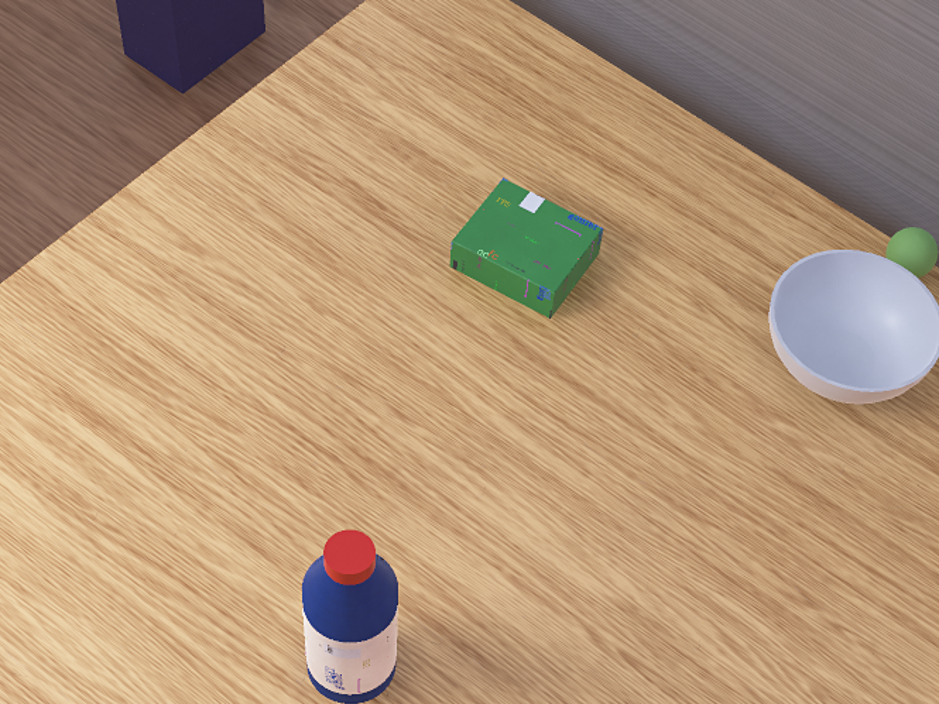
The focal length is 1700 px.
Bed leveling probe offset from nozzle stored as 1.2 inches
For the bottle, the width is 2 inches.
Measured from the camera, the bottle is 40 inches away.
